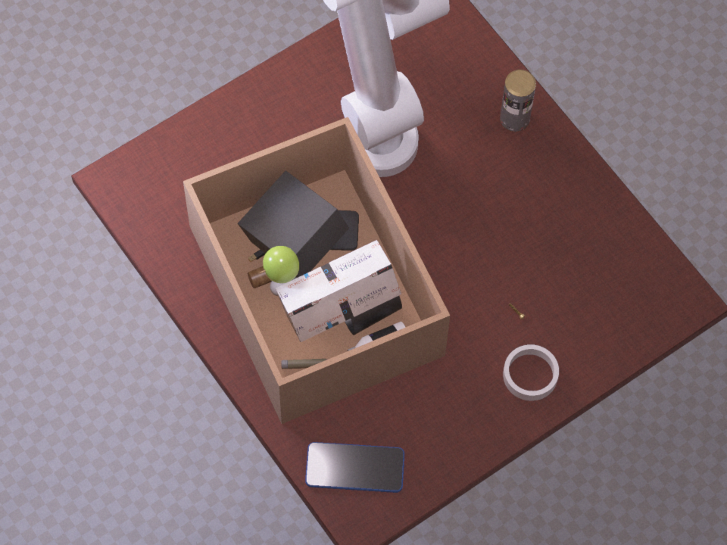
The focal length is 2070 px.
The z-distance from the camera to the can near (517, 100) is 3.56 m.
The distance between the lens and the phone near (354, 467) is 3.39 m.
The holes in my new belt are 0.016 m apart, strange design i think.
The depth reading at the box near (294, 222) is 3.46 m.
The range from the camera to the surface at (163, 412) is 4.22 m.
